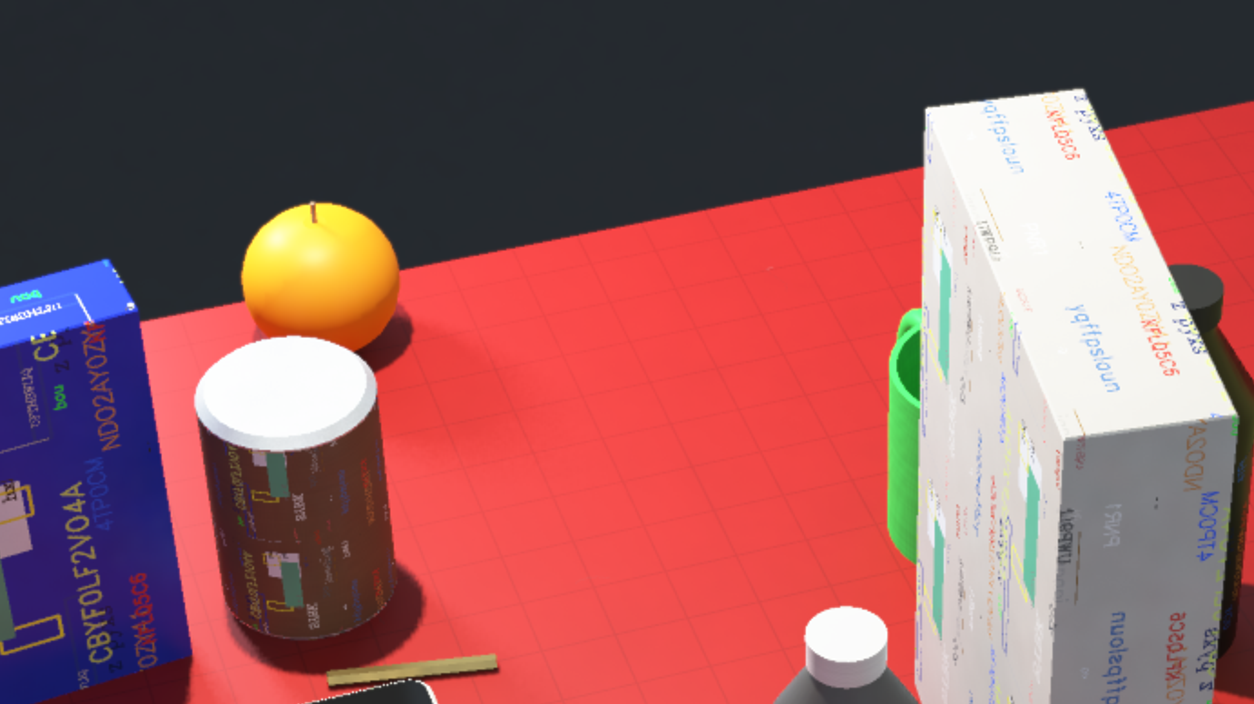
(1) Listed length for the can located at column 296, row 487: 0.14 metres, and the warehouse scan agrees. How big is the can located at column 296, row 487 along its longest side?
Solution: 0.14 metres
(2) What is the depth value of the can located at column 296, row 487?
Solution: 1.68 metres
